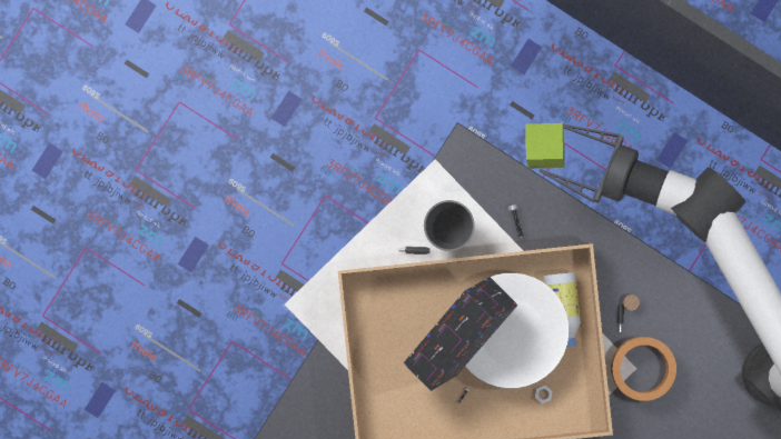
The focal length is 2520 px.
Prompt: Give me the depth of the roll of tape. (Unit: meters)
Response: 4 m

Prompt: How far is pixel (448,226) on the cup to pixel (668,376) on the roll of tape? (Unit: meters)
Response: 0.4 m

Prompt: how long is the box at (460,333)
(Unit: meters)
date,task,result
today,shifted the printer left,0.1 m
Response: 0.2 m

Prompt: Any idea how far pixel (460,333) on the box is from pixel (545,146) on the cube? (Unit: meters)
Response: 0.3 m

